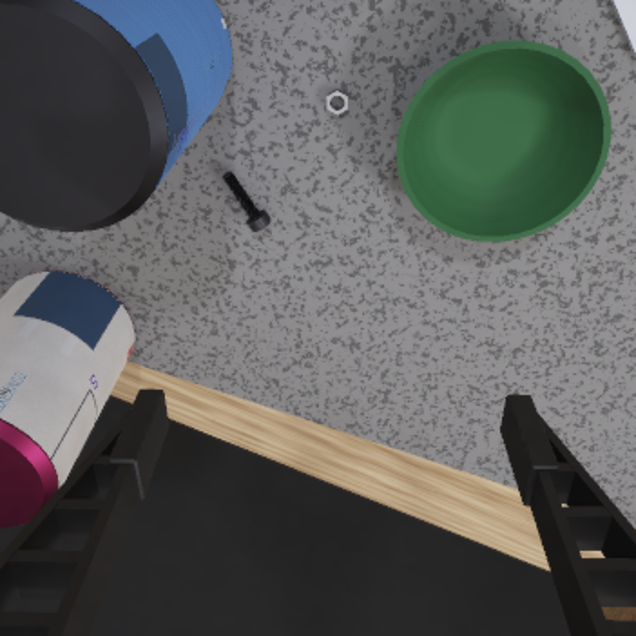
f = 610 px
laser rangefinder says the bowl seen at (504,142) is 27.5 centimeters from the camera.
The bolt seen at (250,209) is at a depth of 30 centimeters.
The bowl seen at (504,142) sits 27.5 centimeters from the camera.
